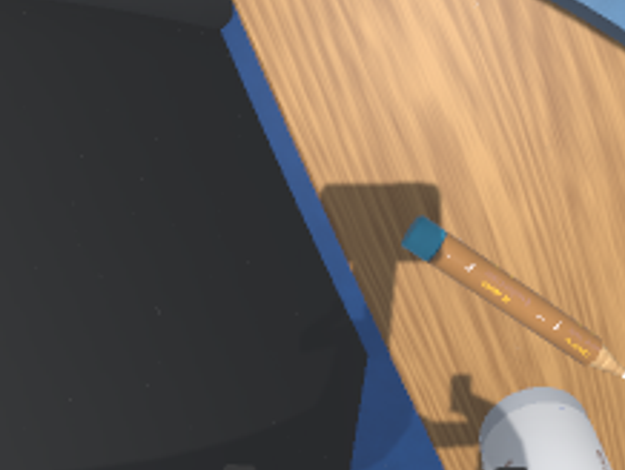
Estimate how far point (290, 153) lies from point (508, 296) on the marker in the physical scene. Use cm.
Straight line: 91.8 centimeters.
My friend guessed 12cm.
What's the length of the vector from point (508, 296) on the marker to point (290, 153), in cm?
Somewhere around 91.8 centimeters.
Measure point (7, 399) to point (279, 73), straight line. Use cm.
27.9 centimeters
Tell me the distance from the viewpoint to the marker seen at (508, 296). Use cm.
Roughly 23.1 centimeters from the viewpoint.
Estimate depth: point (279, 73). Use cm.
It's about 23.9 centimeters away.
